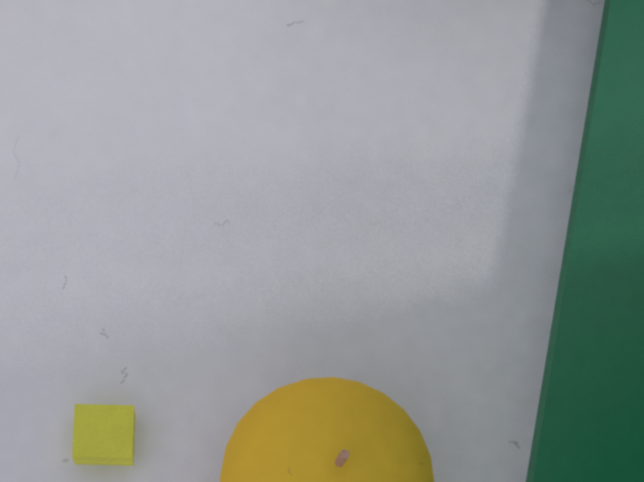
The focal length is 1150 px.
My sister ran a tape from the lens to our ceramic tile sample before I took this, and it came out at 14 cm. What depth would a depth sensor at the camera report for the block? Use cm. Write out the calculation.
True size: about 1.9 cm
Edge pixels: (73, 434), (134, 435)
Size in pixels = sqrt((134 - 73)^2 + (435 - 434)^2) = 61 px
Distance from the camera = focal length * true size / size in pixels = 1150 * 1.9 / 61 = 35.8 cm
